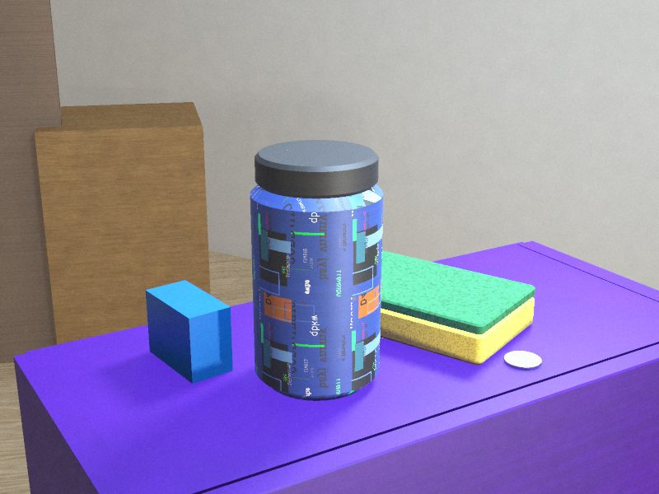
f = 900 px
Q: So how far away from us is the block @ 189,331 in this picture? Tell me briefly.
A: Approximately 0.453 m.
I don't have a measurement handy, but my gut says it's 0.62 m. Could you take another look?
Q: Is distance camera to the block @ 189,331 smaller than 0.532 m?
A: yes
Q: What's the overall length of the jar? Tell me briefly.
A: 0.128 m or so.
